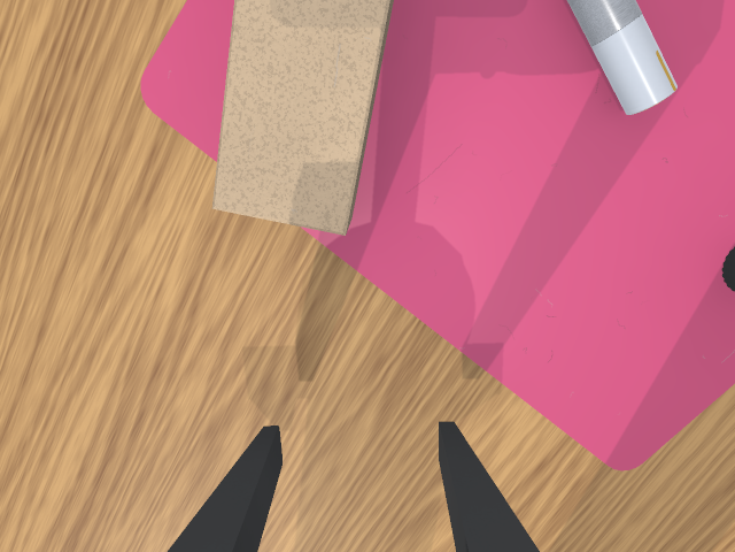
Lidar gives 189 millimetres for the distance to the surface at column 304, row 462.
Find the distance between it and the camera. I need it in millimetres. 189
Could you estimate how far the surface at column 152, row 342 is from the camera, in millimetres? 176
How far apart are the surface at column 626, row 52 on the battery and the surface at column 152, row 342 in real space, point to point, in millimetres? 182
